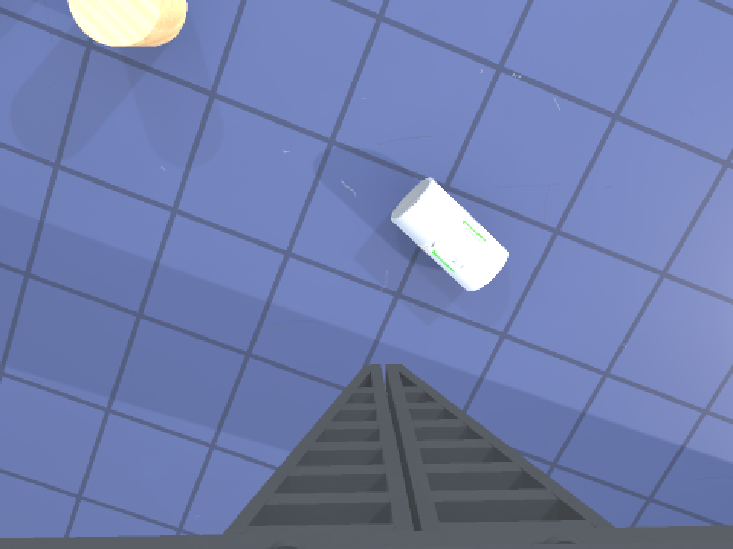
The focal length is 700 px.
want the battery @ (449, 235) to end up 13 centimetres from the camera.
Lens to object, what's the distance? The depth of the battery @ (449, 235) is 30.9 centimetres.
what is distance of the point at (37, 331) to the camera Relative to the camera, the point at (37, 331) sits at a depth of 34.4 centimetres.
